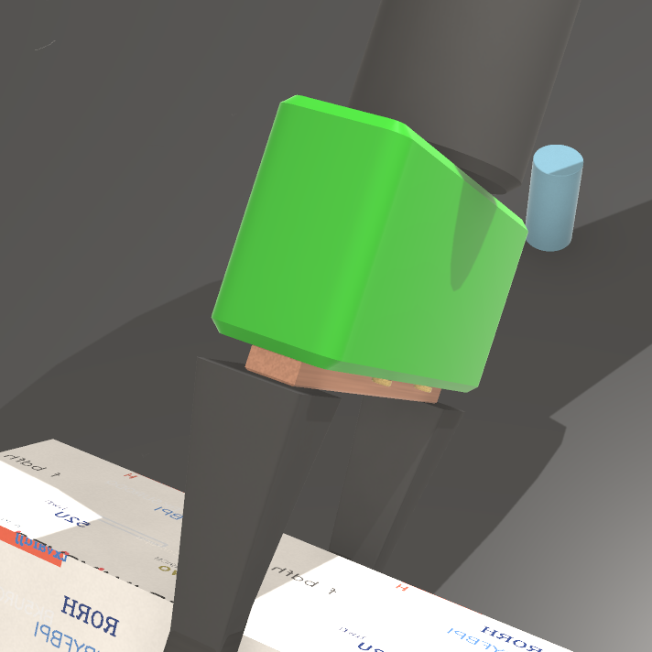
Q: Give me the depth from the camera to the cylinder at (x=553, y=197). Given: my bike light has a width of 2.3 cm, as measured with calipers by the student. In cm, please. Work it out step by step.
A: Physical size ≈ 2.5 cm
Edges: (529, 194), (577, 201)
Size in the image = sqrt((577 - 529)^2 + (201 - 194)^2) = 49 px
Focal length ≈ 1200 px
Depth = focal length * physical size / size in the image = 1200 * 2.5 / 49 = 61.2 cm
